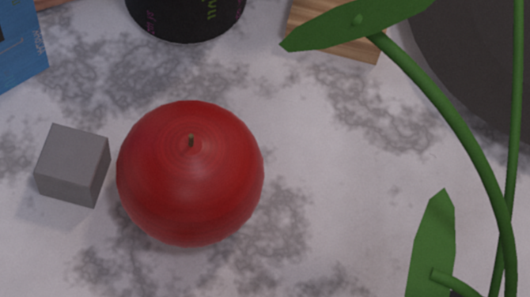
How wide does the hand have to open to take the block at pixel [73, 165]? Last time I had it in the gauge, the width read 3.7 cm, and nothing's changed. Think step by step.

Real size: about 3.7 cm (from the question)
There's nothing to calculate: the width is 3.7 cm.
